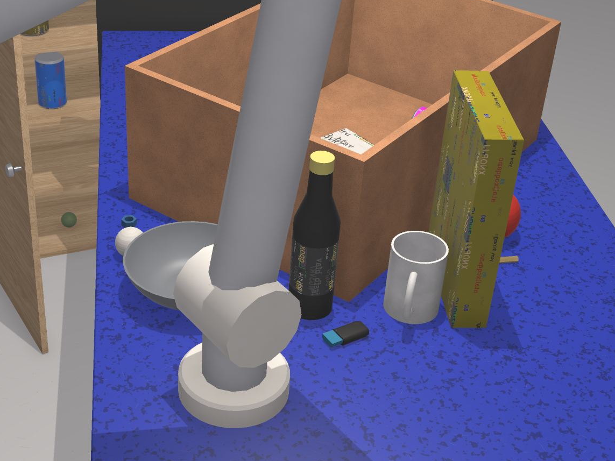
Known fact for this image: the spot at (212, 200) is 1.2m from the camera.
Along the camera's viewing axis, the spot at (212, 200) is 1.2m out.
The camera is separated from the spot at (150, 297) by 1.1m.
